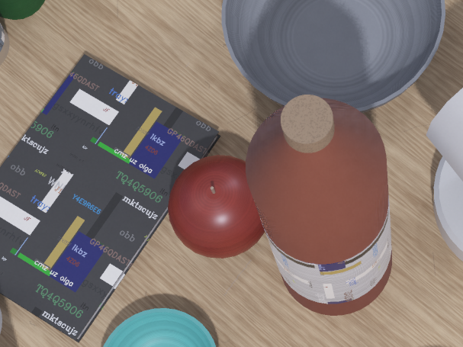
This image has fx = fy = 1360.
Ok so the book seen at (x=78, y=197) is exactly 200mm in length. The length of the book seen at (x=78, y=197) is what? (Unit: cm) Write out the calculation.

Physical size = 20.0 cm (your figure)
So the length is 20.0 cm.
